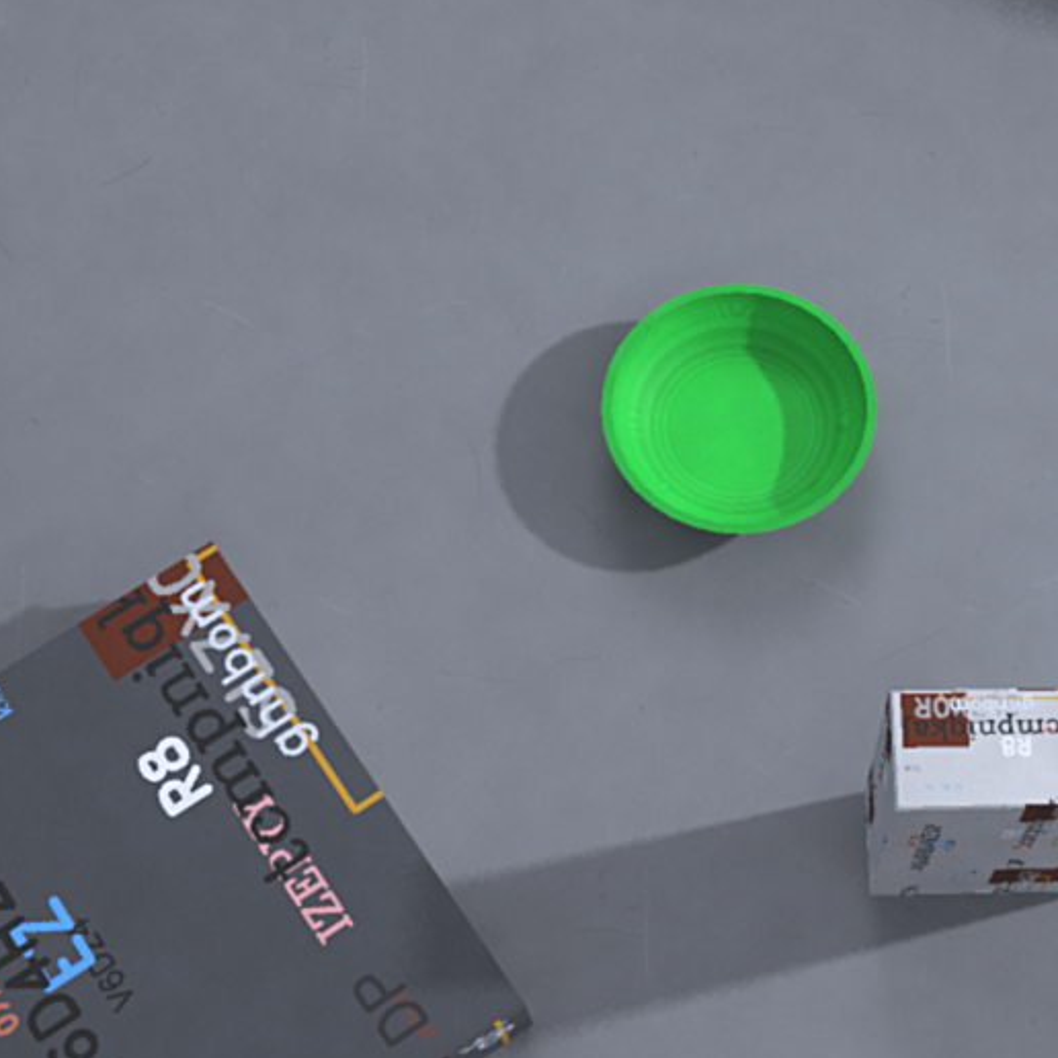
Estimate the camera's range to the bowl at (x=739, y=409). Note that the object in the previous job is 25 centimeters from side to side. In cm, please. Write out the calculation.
True size: about 8.4 cm
Opposite edges: (646, 316), (831, 500)
Apparent size = sqrt((831 - 646)^2 + (500 - 316)^2) = 261 px
Focal length: about 2270 px
Distance from the camera = focal length * true size / apparent size = 2270 * 8.4 / 261 = 73.1 cm
